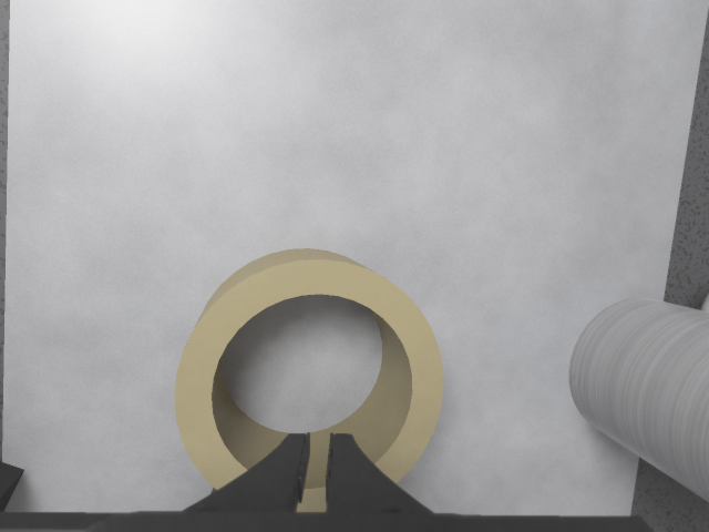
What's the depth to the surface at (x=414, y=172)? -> Around 9.3 in.
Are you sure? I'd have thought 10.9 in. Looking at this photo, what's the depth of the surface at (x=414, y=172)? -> Around 9.3 in.
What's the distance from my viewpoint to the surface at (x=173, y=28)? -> Around 8.2 in.
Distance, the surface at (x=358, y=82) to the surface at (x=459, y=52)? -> Around 2 in.
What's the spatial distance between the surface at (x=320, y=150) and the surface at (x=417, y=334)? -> Around 3.7 in.
